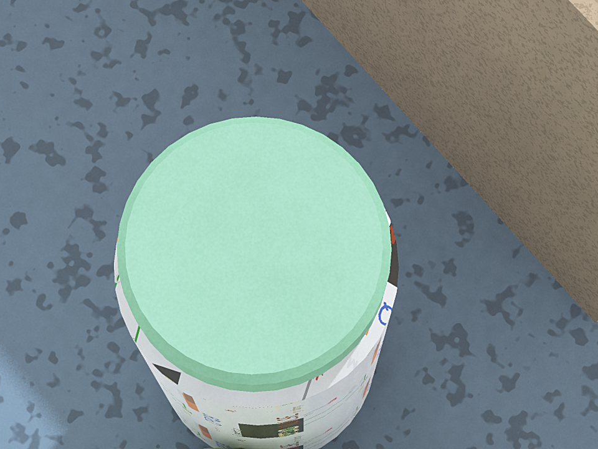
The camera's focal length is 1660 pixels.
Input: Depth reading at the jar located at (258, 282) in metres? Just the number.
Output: 0.359
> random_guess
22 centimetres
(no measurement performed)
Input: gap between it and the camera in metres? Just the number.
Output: 0.359
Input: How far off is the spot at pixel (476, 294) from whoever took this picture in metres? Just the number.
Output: 0.511
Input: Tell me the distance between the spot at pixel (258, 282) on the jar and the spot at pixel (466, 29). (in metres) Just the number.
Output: 0.101
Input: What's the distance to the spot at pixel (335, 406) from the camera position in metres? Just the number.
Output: 0.418
